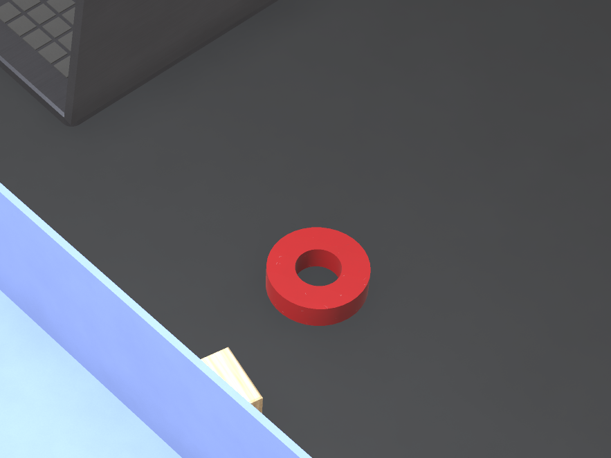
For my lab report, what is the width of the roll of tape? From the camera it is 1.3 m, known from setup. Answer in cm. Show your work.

Depth = 130.0 cm, as given
Edges: (266, 276), (369, 276)
Span in the image = 369 - 266 = 103 px
Focal length ~ 1940 px
Physical span = depth * span in the image / focal length = 130.0 * 103 / 1940 = 6.9 cm
